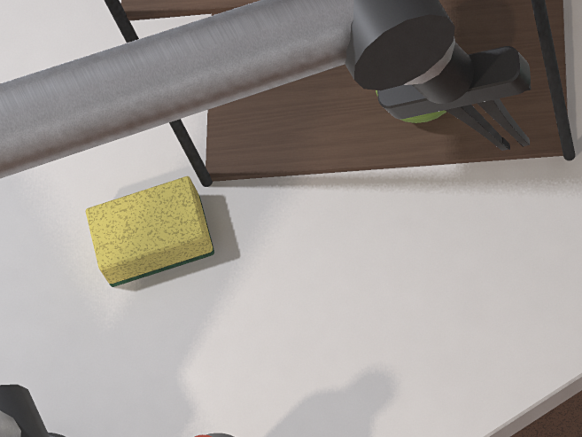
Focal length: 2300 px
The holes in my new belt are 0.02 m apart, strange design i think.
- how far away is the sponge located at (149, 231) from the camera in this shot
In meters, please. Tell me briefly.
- Somewhere near 1.9 m.
